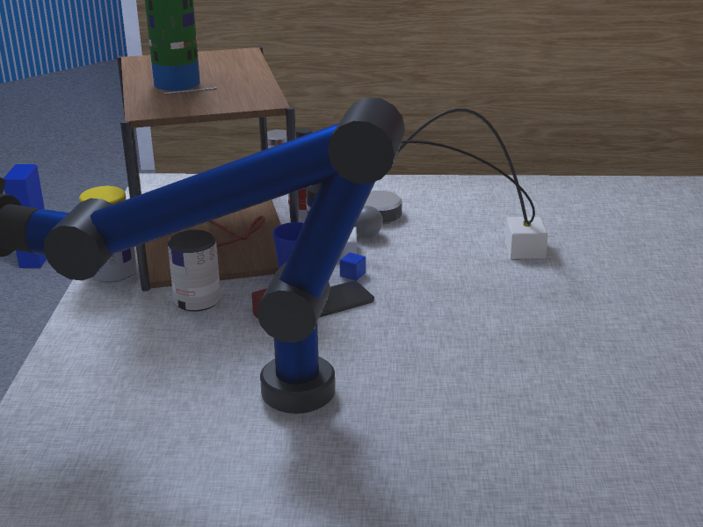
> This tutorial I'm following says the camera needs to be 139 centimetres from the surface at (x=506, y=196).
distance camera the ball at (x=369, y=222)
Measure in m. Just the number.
1.73
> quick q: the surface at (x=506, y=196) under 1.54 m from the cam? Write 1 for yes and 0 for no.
0
